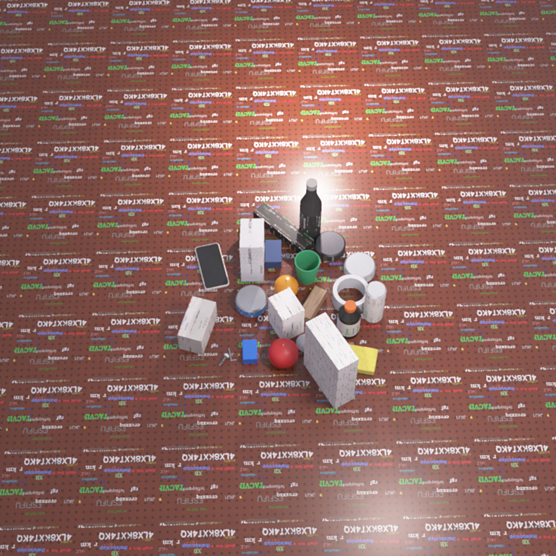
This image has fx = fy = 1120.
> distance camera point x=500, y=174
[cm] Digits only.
323
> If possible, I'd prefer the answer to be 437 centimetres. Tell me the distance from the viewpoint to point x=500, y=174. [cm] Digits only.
323
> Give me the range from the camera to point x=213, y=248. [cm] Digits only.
309
